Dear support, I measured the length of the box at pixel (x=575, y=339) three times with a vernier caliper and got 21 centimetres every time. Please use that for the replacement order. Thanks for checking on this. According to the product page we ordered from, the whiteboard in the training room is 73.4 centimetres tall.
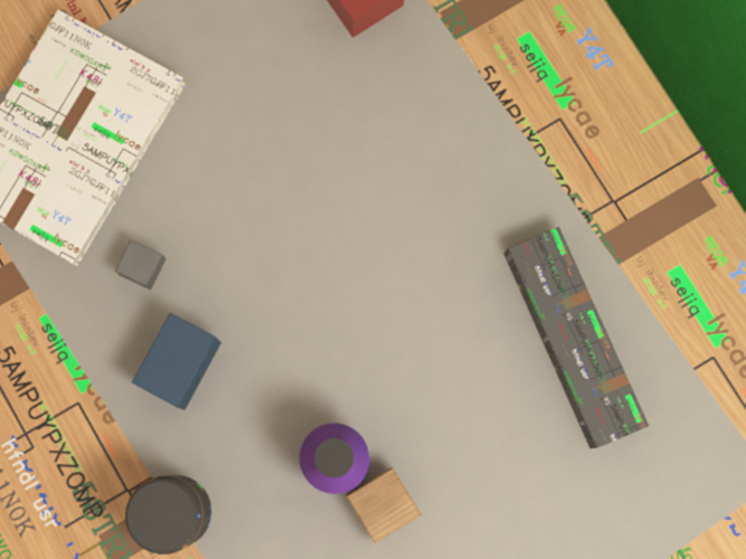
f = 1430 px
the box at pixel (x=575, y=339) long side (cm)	21
